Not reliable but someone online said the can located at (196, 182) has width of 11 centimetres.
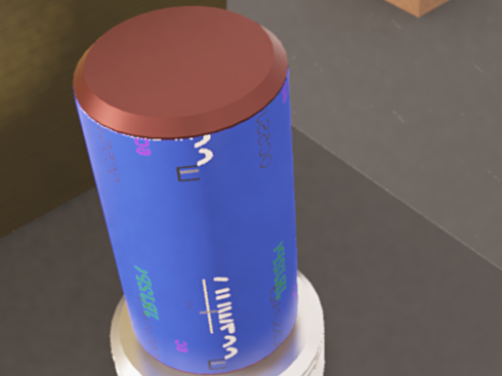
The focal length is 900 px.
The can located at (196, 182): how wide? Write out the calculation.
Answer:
Distance from the camera ≈ 29.5 cm
Edges: (104, 213), (292, 166)
Apparent size = √((292 − 104)² + (213 − 166)²) = 194 px
Actual size = distance from the camera × apparent size ÷ focal length = 29.5 × 194 ÷ 900 = 6.4 cm
